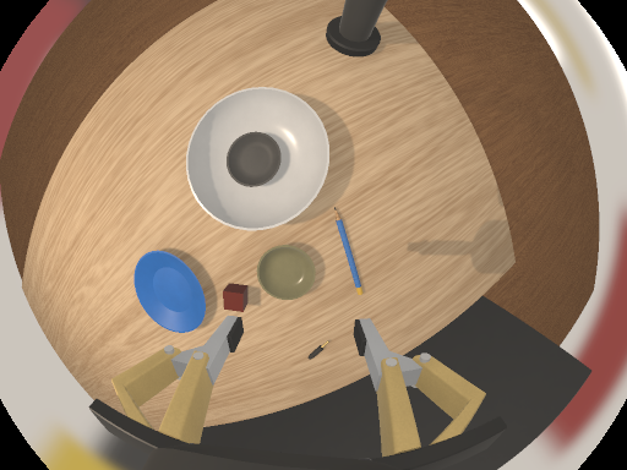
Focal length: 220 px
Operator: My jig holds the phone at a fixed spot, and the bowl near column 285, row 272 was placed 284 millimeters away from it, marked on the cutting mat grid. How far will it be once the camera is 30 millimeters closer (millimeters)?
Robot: That comes to 254 millimeters.
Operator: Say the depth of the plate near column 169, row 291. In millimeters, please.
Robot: The camera is 282 millimeters from the plate near column 169, row 291.
